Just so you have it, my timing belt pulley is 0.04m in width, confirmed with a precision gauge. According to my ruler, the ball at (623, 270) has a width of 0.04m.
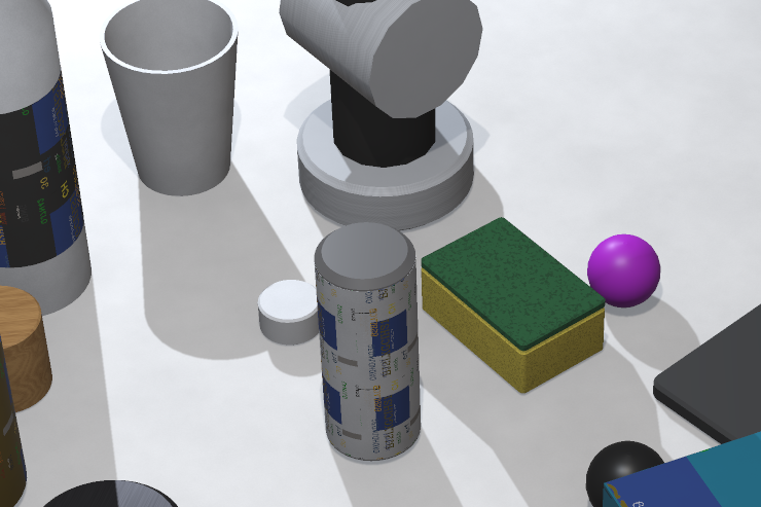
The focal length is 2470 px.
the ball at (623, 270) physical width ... 0.04m
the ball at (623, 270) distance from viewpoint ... 1.41m
